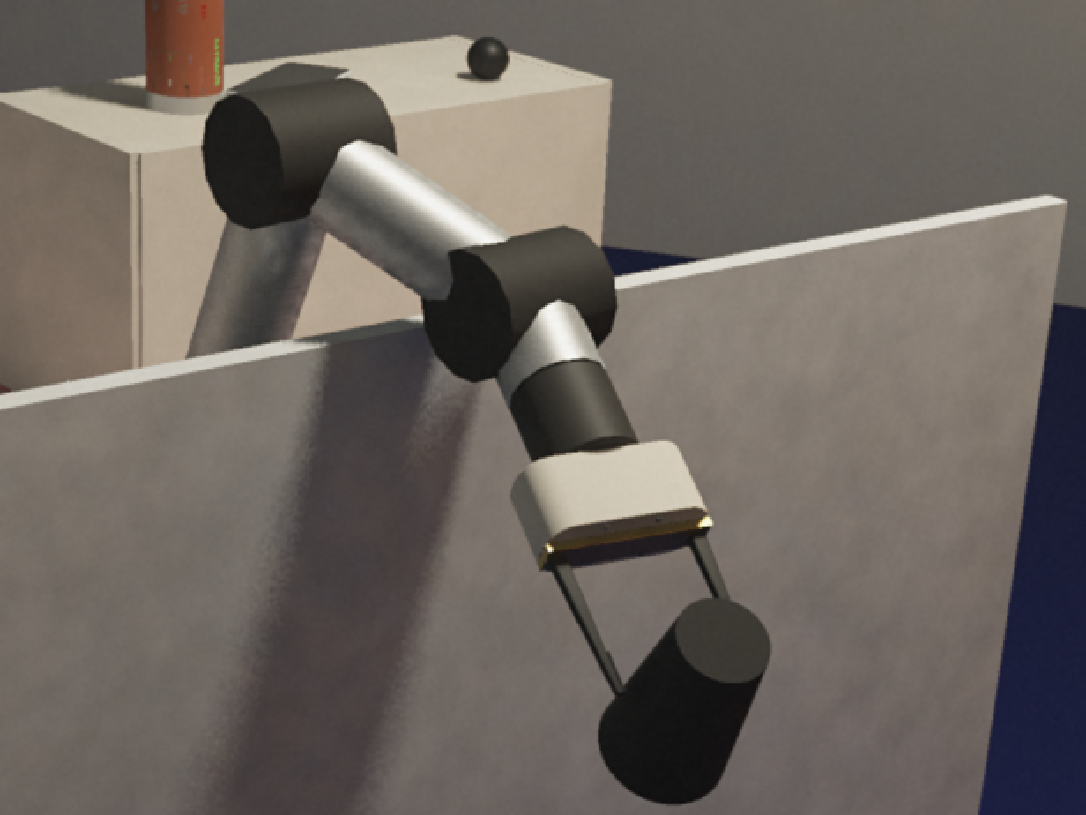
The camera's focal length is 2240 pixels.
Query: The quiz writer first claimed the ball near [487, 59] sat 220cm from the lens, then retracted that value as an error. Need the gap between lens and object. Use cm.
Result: The depth is 205.7cm.
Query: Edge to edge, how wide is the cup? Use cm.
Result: Around 6.6cm across.
